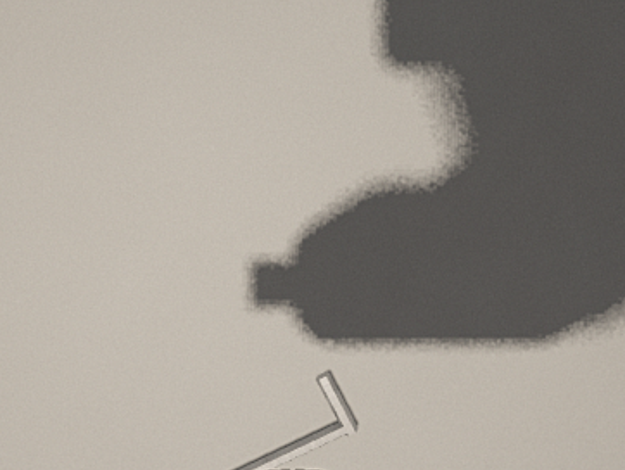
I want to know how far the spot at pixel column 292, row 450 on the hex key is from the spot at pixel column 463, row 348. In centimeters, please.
6.4cm

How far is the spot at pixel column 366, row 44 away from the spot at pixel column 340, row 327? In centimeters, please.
8.6cm

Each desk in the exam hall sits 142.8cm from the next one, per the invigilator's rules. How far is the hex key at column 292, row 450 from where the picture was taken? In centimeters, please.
21.3cm

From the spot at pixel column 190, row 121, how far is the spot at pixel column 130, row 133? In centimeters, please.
1.8cm

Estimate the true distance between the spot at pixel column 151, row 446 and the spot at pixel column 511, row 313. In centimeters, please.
12.4cm

